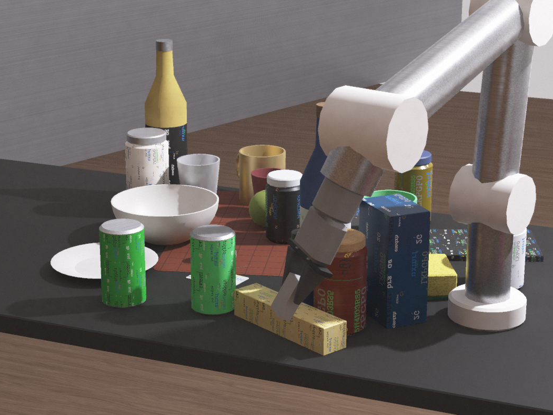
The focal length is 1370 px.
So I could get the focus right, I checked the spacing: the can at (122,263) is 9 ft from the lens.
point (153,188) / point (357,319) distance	3 ft
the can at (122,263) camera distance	9 ft
